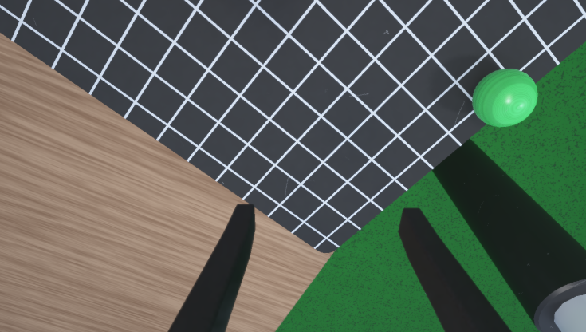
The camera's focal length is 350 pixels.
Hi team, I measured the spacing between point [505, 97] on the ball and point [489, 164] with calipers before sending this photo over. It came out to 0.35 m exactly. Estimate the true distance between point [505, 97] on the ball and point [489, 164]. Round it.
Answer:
0.35 m
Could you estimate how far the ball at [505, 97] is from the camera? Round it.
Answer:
0.22 m
